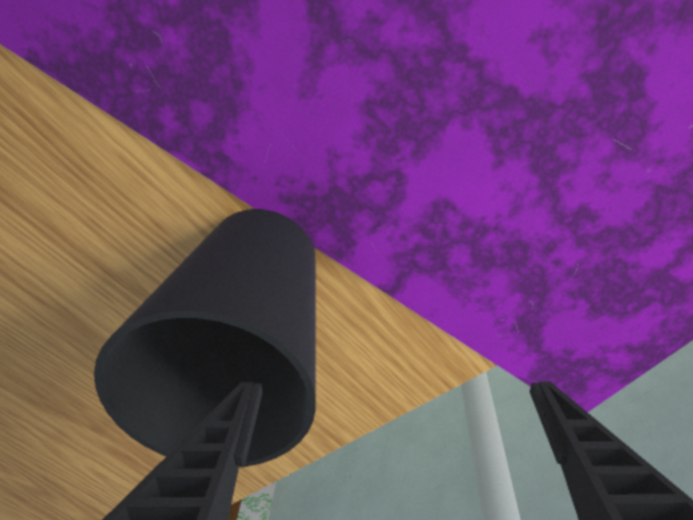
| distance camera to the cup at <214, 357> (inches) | 11 |
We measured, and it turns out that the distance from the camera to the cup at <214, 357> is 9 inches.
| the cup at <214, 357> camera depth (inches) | 9 |
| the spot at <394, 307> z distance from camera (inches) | 10 |
